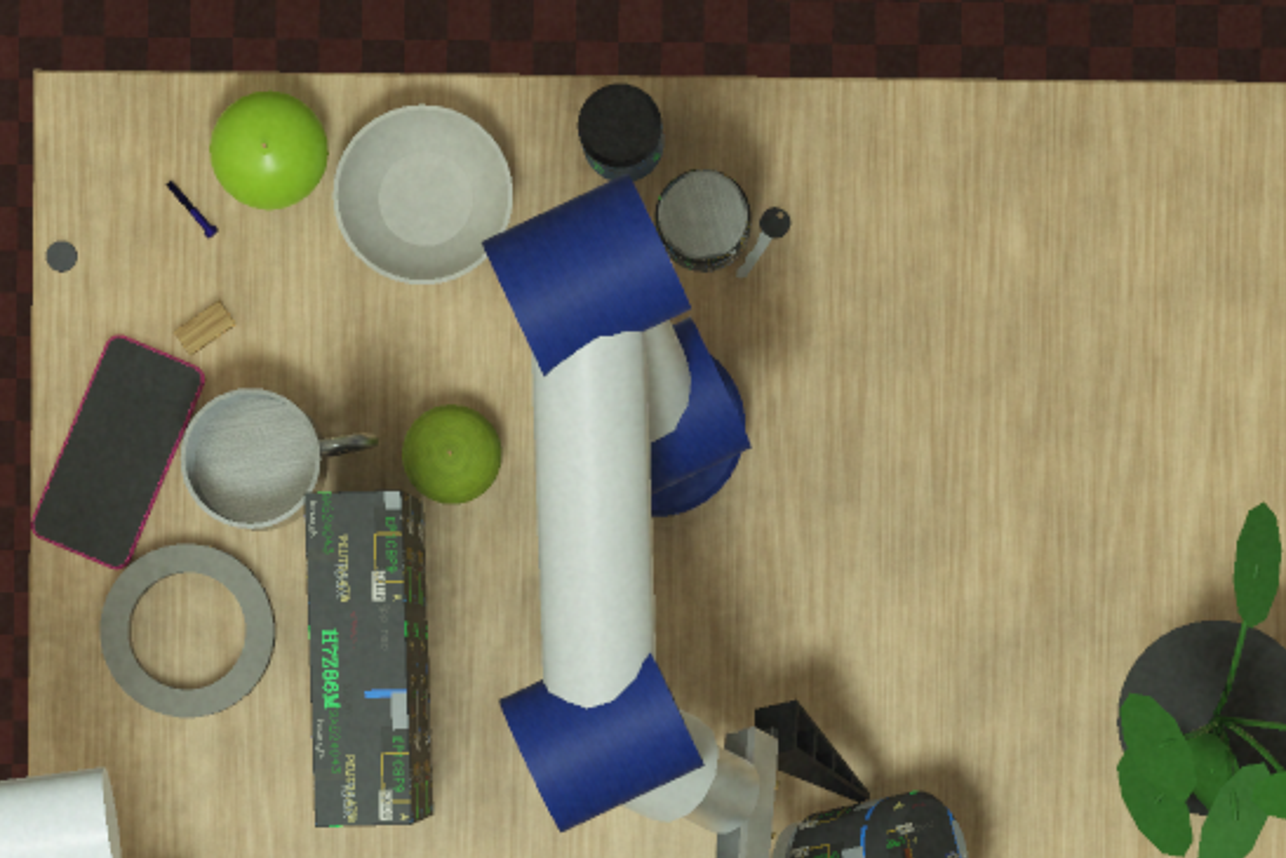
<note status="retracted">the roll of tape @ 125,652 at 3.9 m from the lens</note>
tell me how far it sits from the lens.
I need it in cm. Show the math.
True size ≈ 11.0 cm
Opposite edges: (102, 631), (273, 631)
Apparent size = 273 - 102 = 171 px
Focal length ≈ 6600 px
Depth = focal length * true size / apparent size = 6600 * 11.0 / 171 = 424.6 cm
